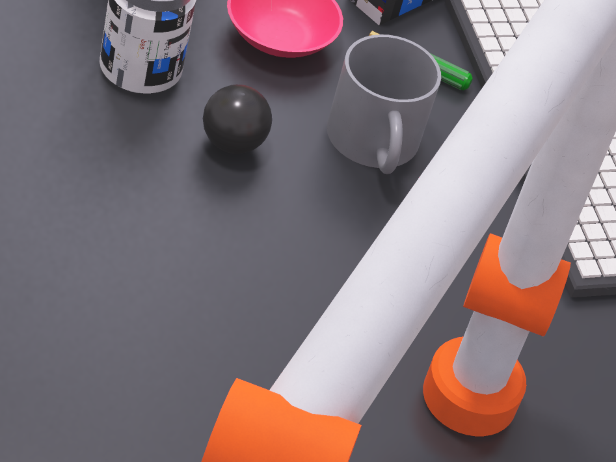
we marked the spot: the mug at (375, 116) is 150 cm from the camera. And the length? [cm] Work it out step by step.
Depth = 150.0 cm (given)
Endpoints: (361, 164), (403, 38)
Apparent size = √((403 − 361)² + (164 − 38)²) = 133 px
Focal length ≈ 1800 px
Physical size = depth × apparent size / focal length = 150.0 × 133 / 1800 = 11.1 cm
